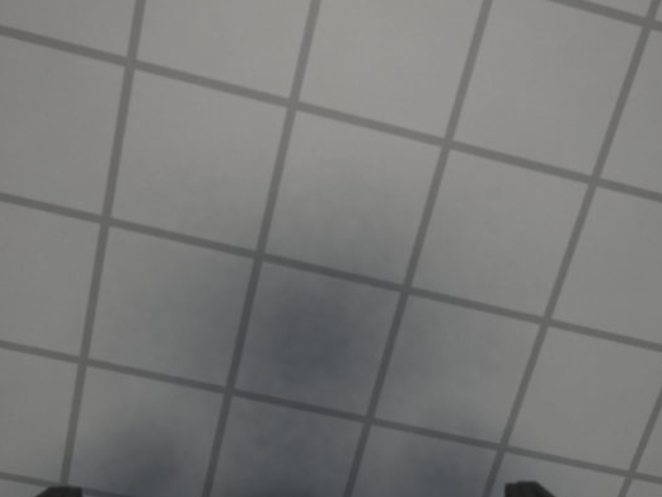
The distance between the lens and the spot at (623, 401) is 18.4 cm.
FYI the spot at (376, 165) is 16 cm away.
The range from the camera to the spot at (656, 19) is 15 cm.
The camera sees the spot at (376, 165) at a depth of 16 cm.
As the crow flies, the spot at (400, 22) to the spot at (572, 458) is 14.5 cm.
